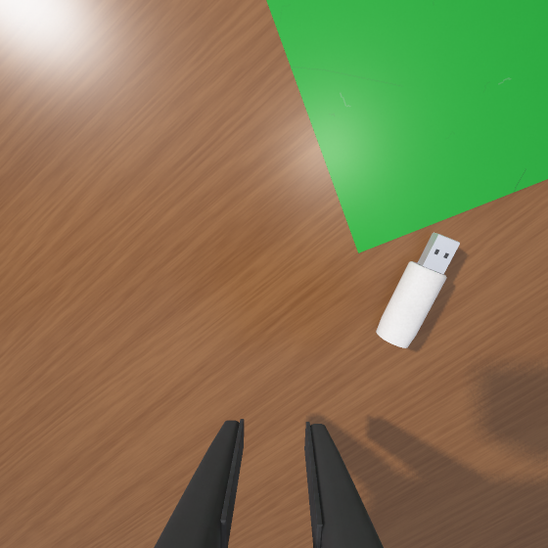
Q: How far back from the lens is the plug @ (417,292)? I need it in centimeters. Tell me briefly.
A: Around 11.4 centimeters.
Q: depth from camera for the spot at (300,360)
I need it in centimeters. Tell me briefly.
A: I'd estimate 13.5 centimeters.
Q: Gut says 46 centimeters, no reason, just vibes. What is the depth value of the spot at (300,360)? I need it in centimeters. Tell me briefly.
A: That's 13.5 centimeters.
